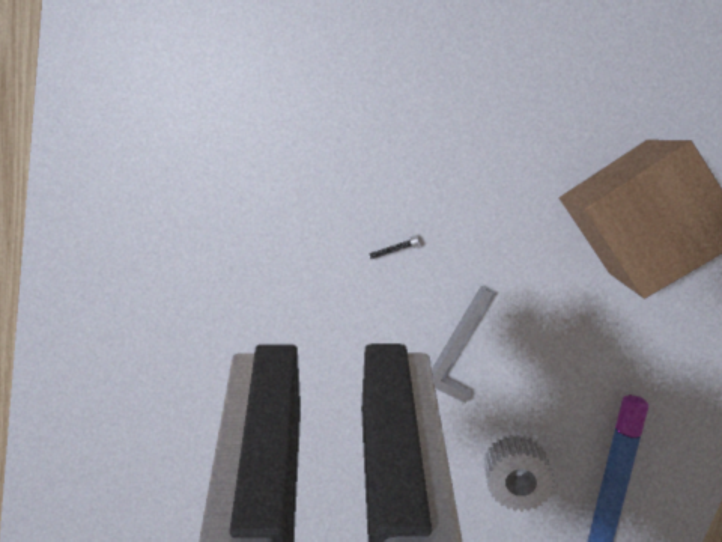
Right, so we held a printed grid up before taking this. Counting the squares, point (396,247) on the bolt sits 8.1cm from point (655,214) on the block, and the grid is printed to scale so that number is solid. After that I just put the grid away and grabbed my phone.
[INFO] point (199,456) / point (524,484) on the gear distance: 13cm
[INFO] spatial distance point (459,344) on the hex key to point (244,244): 8.7cm
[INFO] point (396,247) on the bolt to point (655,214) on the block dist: 8.1cm
